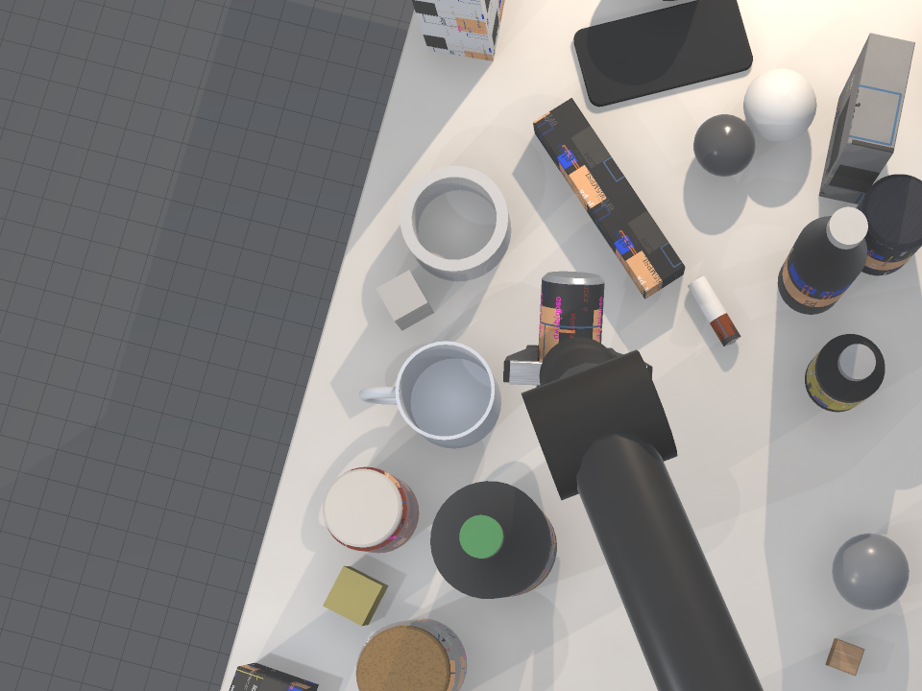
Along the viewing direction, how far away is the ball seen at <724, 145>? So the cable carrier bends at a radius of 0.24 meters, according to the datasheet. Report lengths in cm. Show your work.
Real span ~ 5.5 cm
Edges: (702, 167), (746, 124)
Span in pixels = sqrt((746 - 702)**2 + (167 - 124)**2) = 62 px
Focal length ~ 1570 px
Distance = focal length * real span / span in pixels = 1570 * 5.5 / 62 = 139.3 cm
